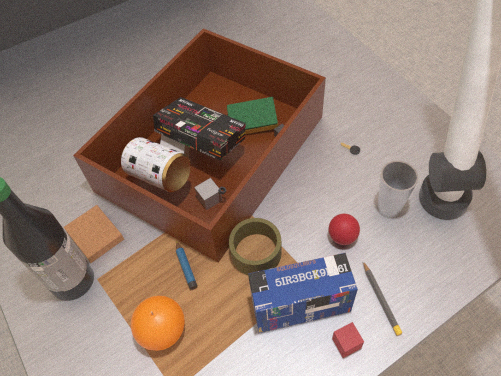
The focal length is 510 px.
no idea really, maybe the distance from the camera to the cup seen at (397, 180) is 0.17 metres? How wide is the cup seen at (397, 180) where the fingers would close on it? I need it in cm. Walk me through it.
Depth ≈ 88.7 cm
Opposite edges: (380, 180), (409, 197)
Apparent span = √((409 - 380)² + (197 - 180)²) = 34 px
Actual span = depth · apparent span / focal length = 88.7 · 34 / 510 = 5.9 cm
